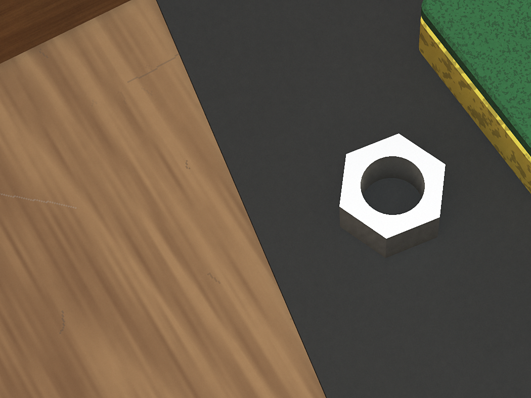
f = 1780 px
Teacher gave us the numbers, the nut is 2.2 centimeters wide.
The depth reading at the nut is 40 centimeters.
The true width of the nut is 2.2 centimeters.
